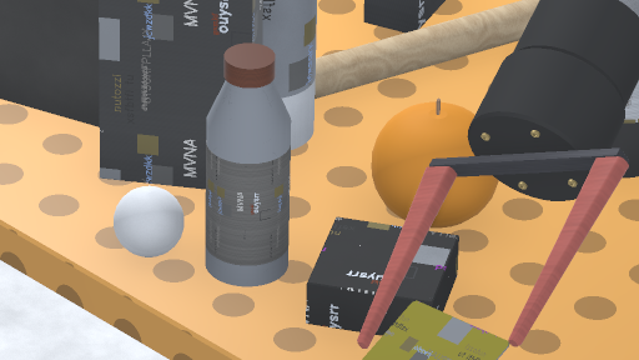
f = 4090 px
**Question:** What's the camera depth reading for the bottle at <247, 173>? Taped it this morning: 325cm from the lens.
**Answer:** 325cm.

